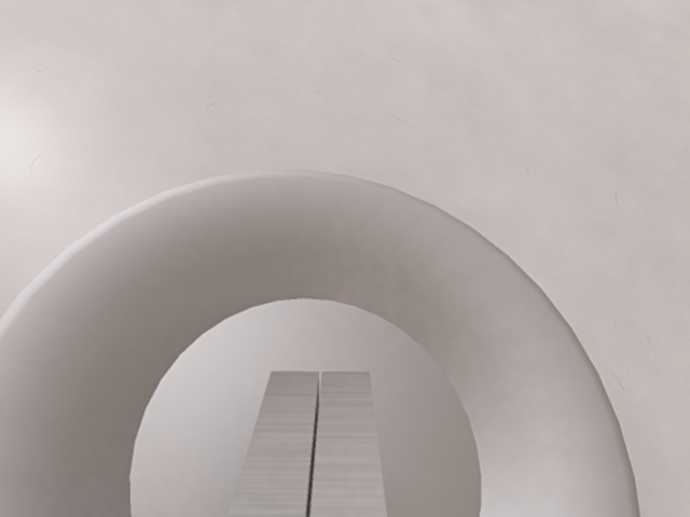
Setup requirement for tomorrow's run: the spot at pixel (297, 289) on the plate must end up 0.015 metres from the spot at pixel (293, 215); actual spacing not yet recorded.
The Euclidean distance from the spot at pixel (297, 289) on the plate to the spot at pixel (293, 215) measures 0.021 metres.
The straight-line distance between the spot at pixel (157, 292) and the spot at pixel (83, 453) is 0.041 metres.
